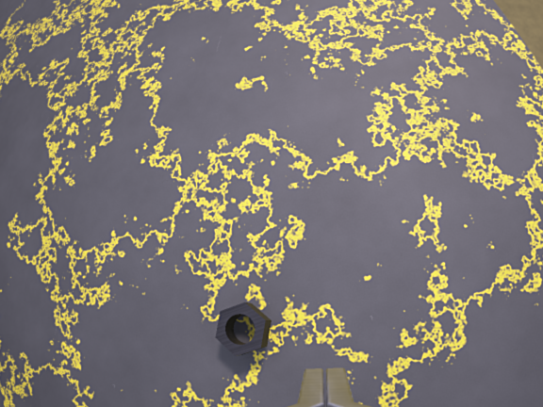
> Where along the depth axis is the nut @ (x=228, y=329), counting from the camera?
10.2 inches
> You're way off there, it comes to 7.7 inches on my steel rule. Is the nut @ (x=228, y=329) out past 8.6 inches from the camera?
no
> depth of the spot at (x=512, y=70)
8.2 inches
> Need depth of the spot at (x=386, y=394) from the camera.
6.9 inches
